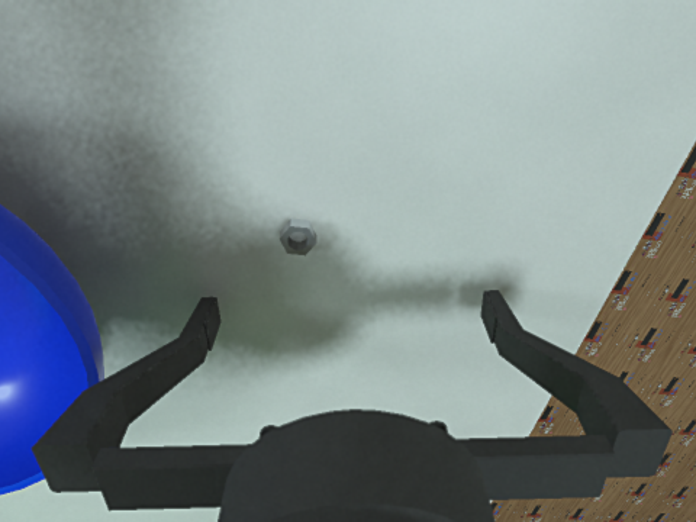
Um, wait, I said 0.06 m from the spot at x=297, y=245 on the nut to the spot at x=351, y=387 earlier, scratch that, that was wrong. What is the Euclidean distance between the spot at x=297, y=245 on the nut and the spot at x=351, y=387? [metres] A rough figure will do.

They're about 0.07 m apart.

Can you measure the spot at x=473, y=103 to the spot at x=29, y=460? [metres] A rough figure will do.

Around 0.17 m.

